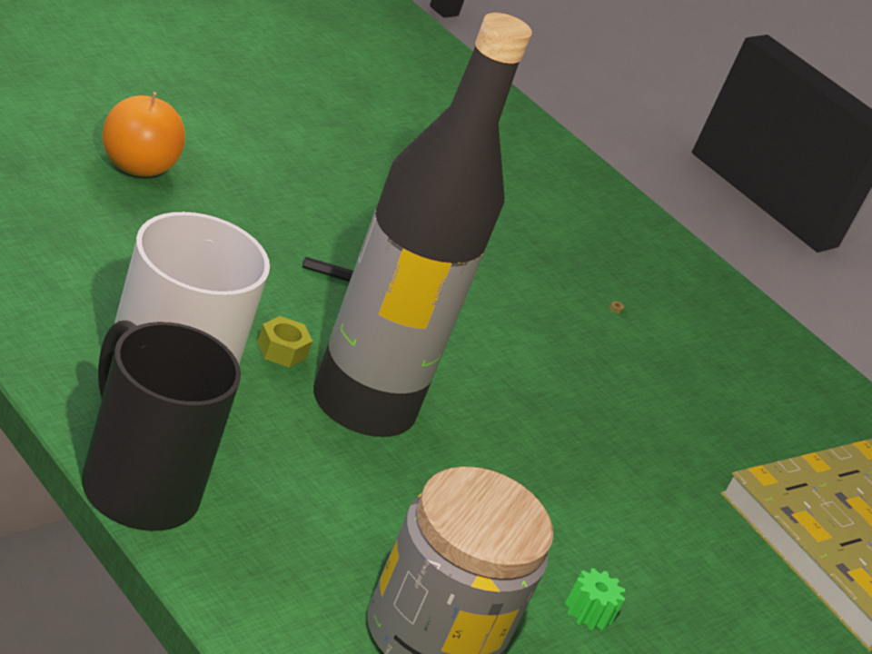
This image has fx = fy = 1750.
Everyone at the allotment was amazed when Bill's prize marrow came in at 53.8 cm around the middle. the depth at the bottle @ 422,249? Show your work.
Physical span ≈ 7.4 cm
Edge pixels: (378, 204), (487, 243)
Span in pixels = √((487 - 378)² + (243 - 204)²) = 116 px
Distance from the camera = focal length · physical span / span in pixels = 1750 · 7.4 / 116 = 111.6 cm
